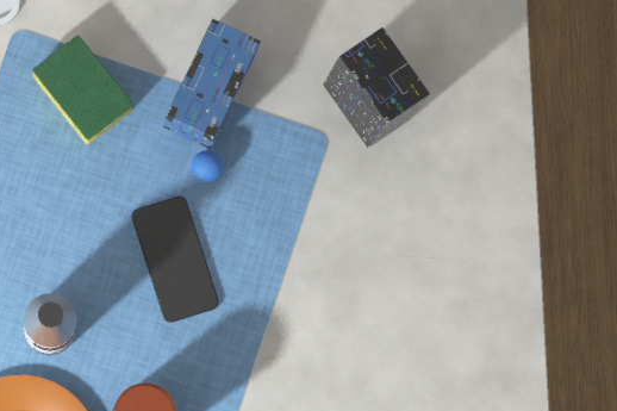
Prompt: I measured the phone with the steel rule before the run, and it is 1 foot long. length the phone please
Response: 1 foot.

